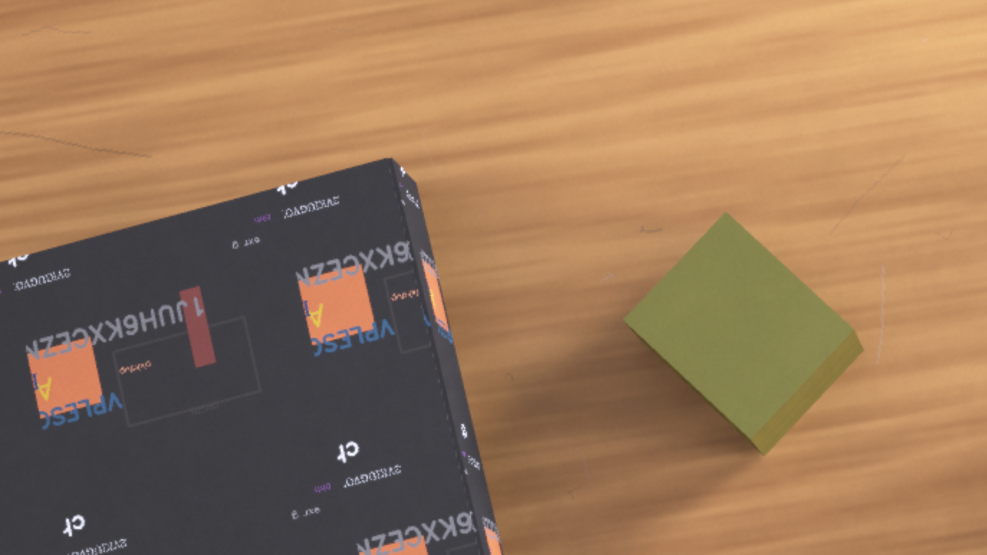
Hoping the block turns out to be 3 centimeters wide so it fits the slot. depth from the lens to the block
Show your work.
Real size ~ 4.8 cm
Opposite edges: (674, 266), (817, 400)
Apparent size = sqrt((817 - 674)**2 + (400 - 266)**2) = 196 px
Focal length ~ 3390 px
Distance from the camera = focal length * real size / apparent size = 3390 * 4.8 / 196 = 83.0 cm
